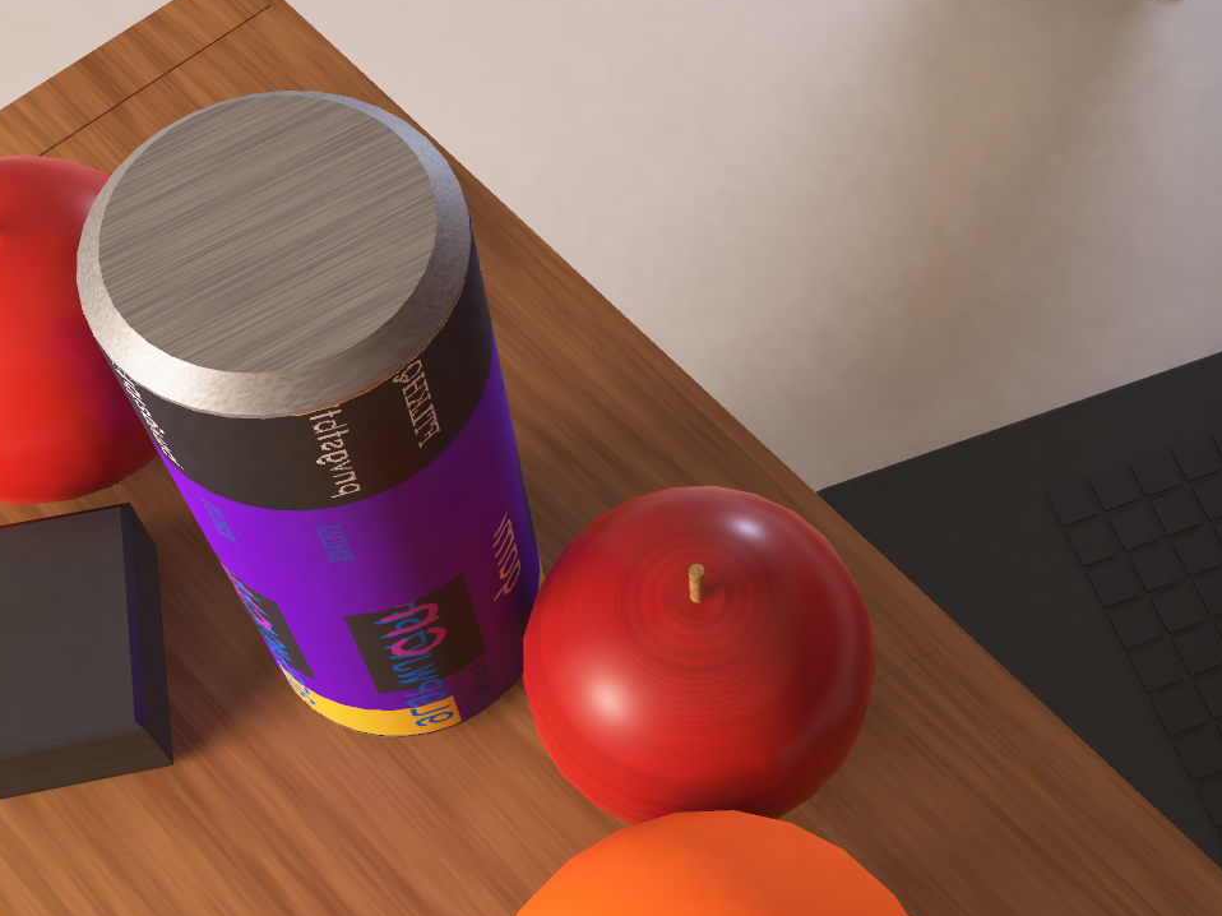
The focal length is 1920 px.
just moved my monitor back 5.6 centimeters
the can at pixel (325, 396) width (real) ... 5.3 centimeters
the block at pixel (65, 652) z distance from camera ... 34.7 centimeters
